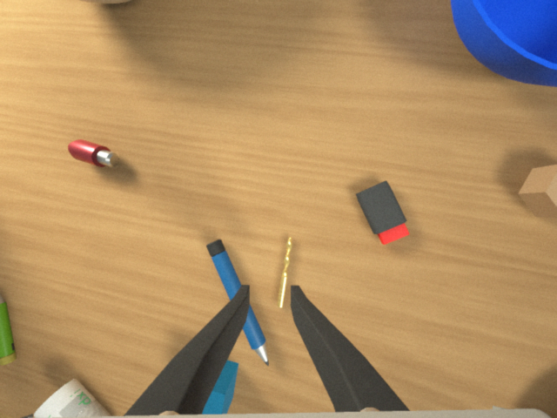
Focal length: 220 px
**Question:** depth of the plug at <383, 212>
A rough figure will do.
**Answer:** 0.18 m

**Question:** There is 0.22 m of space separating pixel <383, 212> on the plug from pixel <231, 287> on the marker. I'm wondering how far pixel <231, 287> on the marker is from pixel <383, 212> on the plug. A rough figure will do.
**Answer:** 0.22 m

